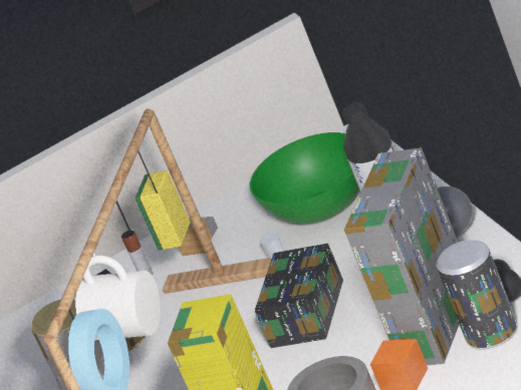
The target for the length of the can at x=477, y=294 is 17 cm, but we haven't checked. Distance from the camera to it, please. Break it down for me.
Actual span ≈ 13.5 cm
Edge pixels: (457, 242), (496, 346)
Span in pixels = √((496 − 457)² + (346 − 242)²) = 111 px
Focal length ≈ 2830 px
Depth = focal length × actual span ÷ span in pixels = 2830 × 13.5 ÷ 111 = 344.2 cm
